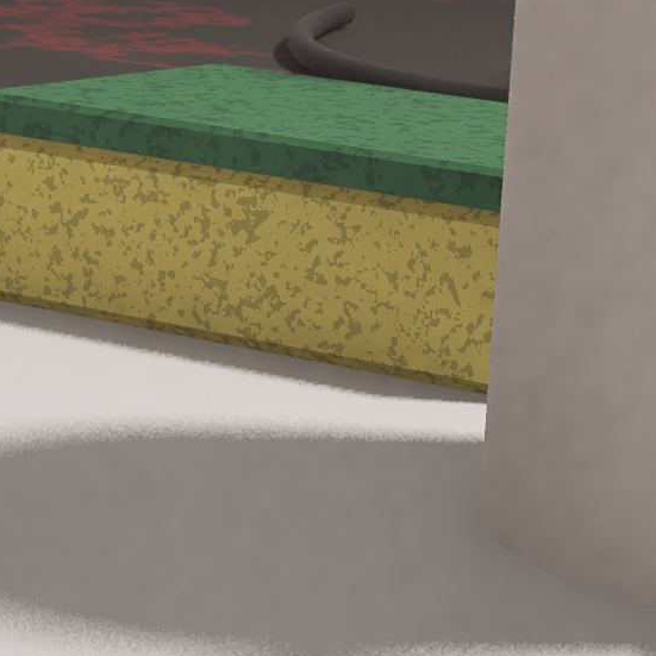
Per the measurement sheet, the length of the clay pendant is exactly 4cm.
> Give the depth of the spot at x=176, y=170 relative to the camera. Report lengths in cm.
45
